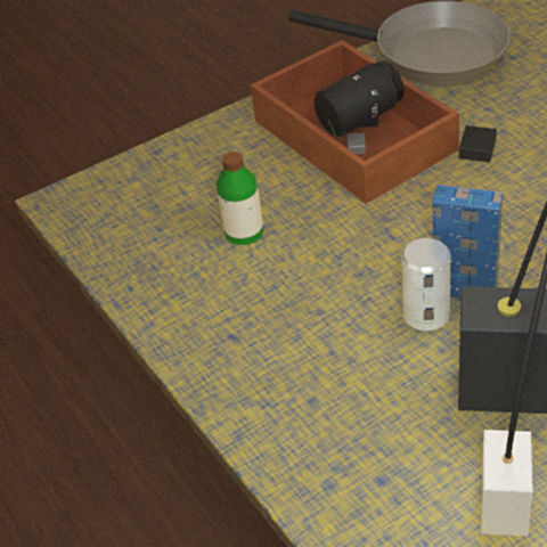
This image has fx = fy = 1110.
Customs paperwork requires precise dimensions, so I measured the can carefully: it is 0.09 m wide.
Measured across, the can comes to 0.09 m.
